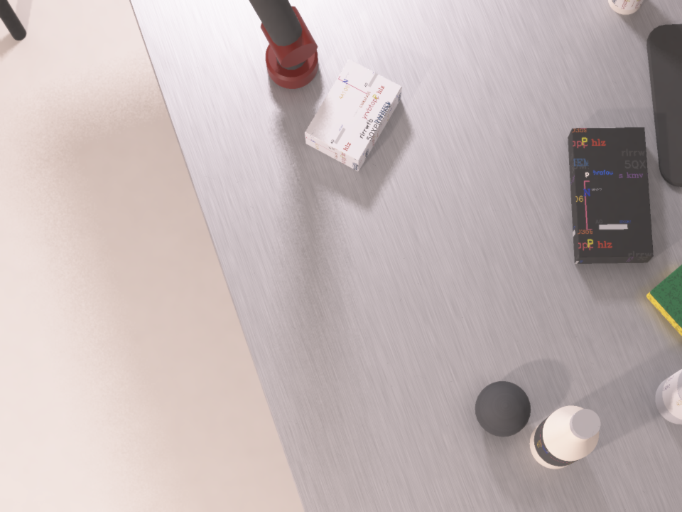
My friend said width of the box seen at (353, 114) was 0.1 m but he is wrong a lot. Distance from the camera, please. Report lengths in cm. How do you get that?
Real size ≈ 8.3 cm
Edges: (325, 98), (382, 131)
Size in pixels = sqrt((382 - 325)^2 + (131 - 98)^2) = 66 px
Focal length ≈ 1320 px
Distance from the camera = focal length * real size / size in pixels = 1320 * 8.3 / 66 = 166.0 cm
